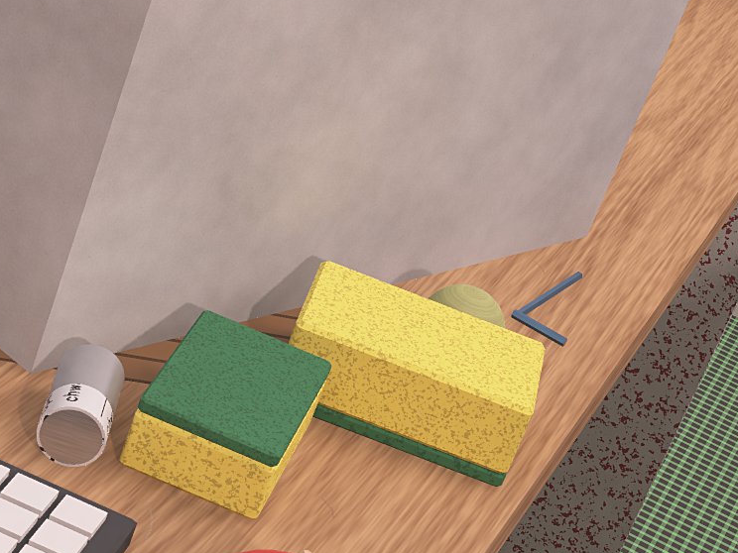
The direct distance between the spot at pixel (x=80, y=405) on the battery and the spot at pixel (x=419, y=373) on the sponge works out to 15cm.
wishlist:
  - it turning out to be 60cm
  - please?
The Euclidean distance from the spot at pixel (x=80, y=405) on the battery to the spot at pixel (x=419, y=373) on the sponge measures 15cm.
